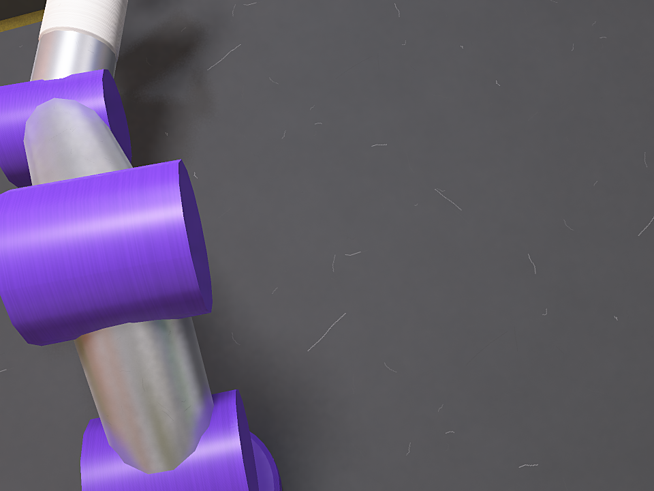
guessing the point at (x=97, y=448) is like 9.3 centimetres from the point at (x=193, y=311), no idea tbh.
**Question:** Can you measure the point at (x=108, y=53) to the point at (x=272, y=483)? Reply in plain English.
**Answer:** The 3D distance between the point at (x=108, y=53) and the point at (x=272, y=483) comes to 36.5 centimetres.

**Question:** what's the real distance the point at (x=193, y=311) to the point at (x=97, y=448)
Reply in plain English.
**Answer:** The 3D distance between the point at (x=193, y=311) and the point at (x=97, y=448) comes to 10.7 centimetres.

